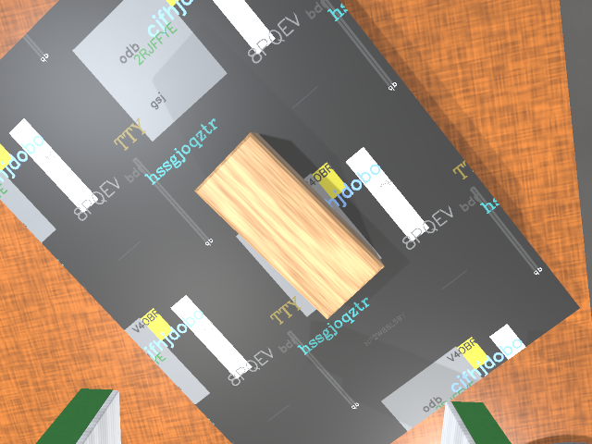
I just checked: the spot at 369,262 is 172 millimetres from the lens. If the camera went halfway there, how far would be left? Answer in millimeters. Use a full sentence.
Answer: It works out to 86 millimetres.
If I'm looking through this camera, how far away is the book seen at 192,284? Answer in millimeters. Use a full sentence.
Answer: The book seen at 192,284 has a depth from the camera of 203 millimetres.
